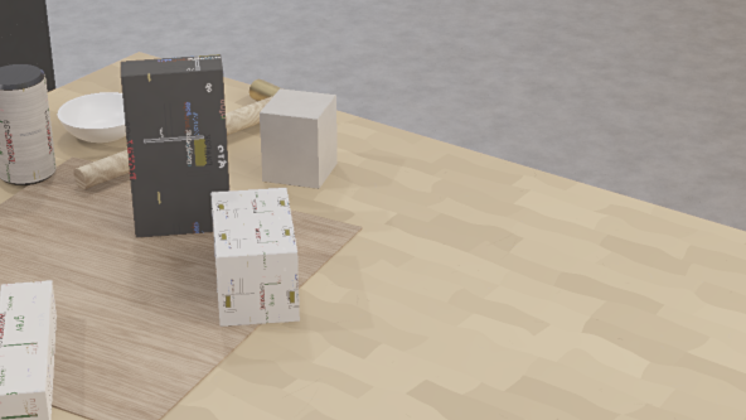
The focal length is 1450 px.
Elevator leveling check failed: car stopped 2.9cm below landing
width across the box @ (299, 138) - 8cm
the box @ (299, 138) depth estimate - 157cm
